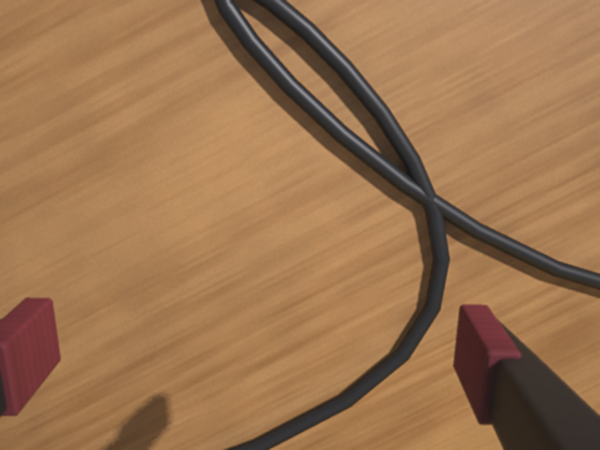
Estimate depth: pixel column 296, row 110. 20.2 centimetres
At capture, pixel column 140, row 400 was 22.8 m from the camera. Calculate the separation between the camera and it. Roughly 22.8 centimetres. The 22.8 m figure must have the wrong number or unit.
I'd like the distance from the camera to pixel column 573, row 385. 24.1 centimetres
